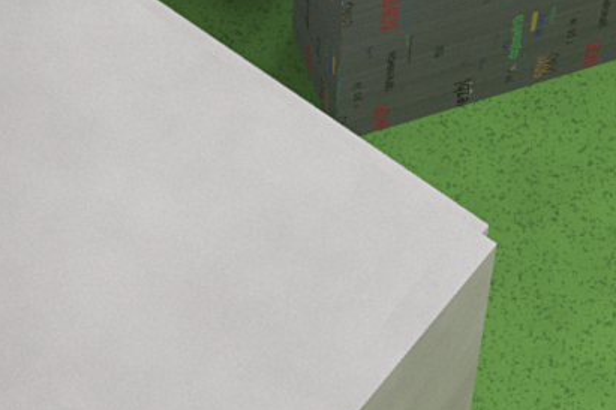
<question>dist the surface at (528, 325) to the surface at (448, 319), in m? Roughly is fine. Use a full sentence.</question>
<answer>The segment joining the surface at (528, 325) and the surface at (448, 319) has a length of 0.34 metres.</answer>
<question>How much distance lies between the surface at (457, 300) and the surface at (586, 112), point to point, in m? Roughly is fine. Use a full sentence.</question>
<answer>A straight line from the surface at (457, 300) to the surface at (586, 112) would be 0.39 metres long.</answer>
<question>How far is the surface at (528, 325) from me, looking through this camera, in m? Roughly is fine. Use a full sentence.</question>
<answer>The z-distance from the camera to the surface at (528, 325) is 1.21 metres.</answer>
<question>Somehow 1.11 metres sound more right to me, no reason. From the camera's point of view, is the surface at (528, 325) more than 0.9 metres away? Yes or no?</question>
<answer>Yes.</answer>
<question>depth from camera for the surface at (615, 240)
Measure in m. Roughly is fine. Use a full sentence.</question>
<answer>The surface at (615, 240) has a depth from the camera of 1.23 metres.</answer>
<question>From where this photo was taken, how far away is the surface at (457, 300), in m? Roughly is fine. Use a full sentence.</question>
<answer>The camera sees the surface at (457, 300) at a depth of 0.87 metres.</answer>
